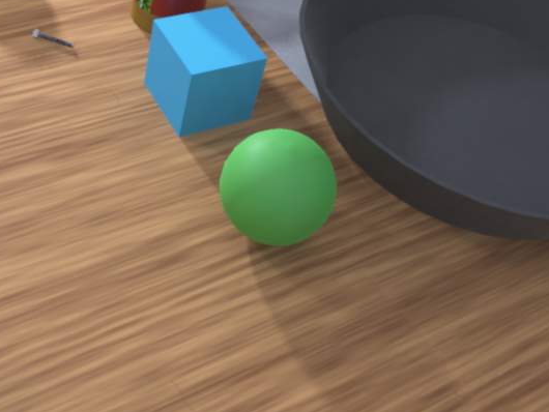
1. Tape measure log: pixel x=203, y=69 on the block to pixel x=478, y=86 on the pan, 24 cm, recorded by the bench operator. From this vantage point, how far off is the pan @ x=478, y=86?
67.9 cm
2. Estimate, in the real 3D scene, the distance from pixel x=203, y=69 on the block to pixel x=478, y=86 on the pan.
24 cm
